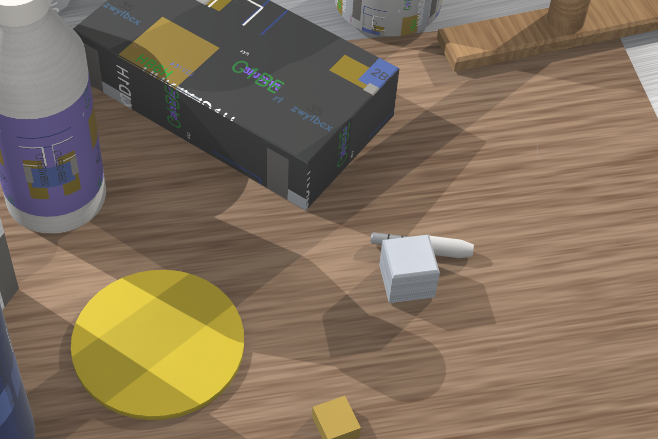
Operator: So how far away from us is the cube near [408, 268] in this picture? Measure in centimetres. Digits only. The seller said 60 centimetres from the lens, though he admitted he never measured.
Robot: 66.2
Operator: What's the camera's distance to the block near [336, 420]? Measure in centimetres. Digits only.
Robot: 62.4
